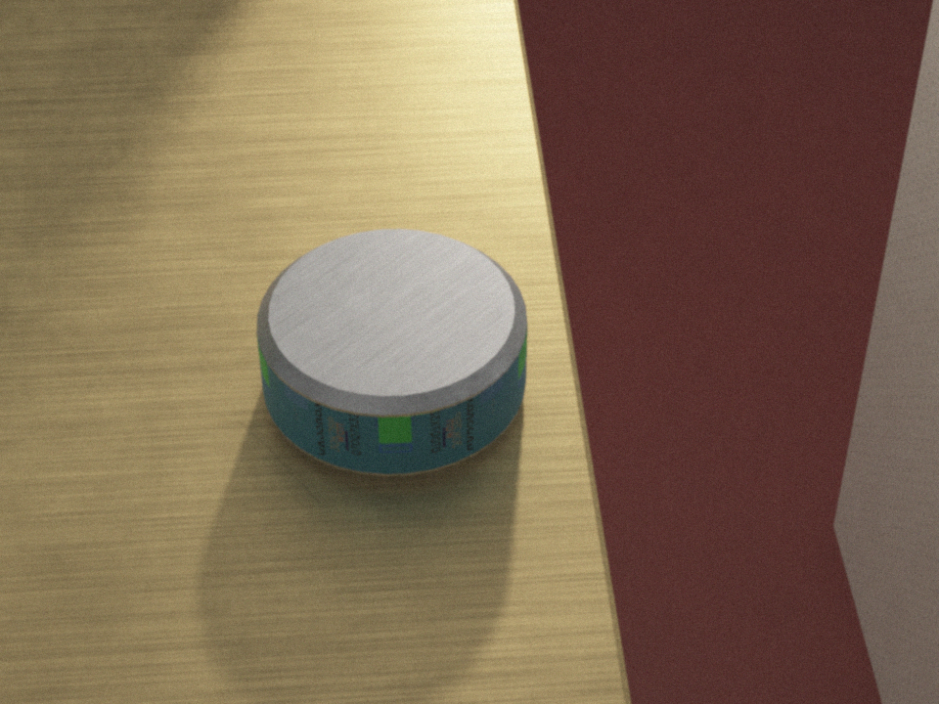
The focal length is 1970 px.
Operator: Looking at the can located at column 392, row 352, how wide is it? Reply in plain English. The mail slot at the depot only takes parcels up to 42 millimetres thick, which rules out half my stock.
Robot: The span of the can located at column 392, row 352 from edge to edge is 83 millimetres.
